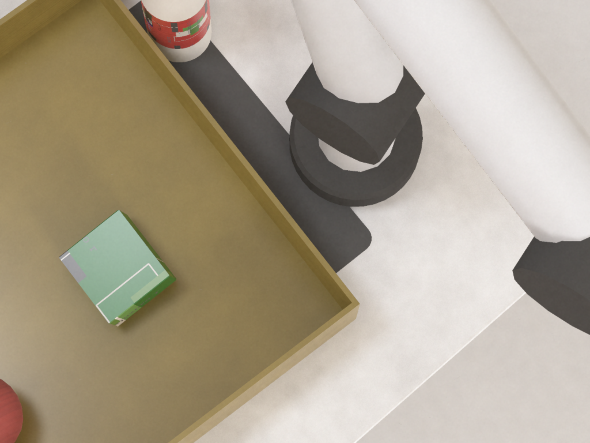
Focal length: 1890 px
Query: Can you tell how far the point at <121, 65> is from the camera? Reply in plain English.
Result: It's 5.8 ft away.
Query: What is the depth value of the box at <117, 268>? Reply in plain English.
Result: Roughly 5.5 ft from the viewpoint.
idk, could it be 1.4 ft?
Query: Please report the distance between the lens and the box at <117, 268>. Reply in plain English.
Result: Estimated at 5.5 ft.
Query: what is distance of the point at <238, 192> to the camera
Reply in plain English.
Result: About 5.7 ft.
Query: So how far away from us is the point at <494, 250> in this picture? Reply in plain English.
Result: Close to 5.7 ft.
